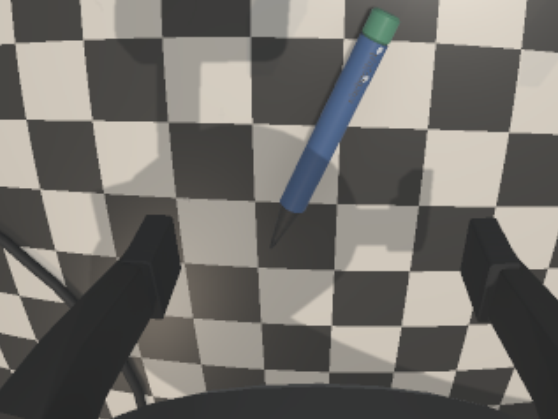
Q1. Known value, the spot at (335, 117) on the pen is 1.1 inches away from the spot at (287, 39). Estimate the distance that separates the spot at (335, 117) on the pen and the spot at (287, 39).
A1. 1.1 inches.

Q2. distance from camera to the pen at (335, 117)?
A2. 5.9 inches.

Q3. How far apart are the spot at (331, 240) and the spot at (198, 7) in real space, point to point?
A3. 3.6 inches.

